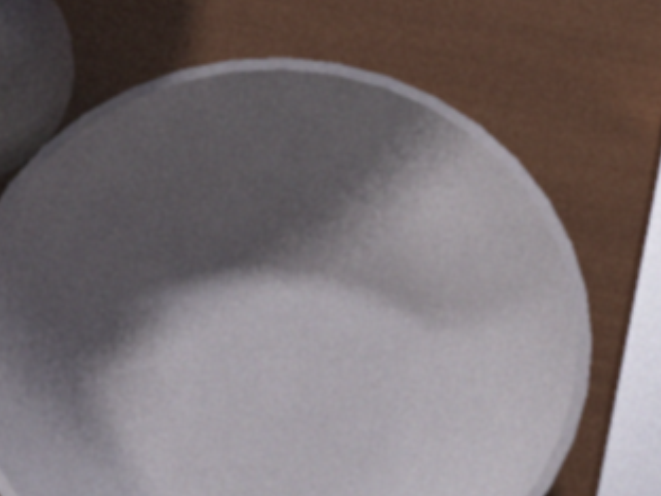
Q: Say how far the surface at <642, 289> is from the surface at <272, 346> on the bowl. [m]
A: 0.893 m
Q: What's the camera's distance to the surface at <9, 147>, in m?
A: 0.719 m
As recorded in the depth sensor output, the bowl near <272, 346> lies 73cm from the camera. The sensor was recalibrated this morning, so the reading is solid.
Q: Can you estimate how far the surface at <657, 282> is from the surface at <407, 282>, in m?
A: 0.887 m
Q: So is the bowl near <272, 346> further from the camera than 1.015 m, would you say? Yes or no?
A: No
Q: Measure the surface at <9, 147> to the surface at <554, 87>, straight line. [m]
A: 0.137 m
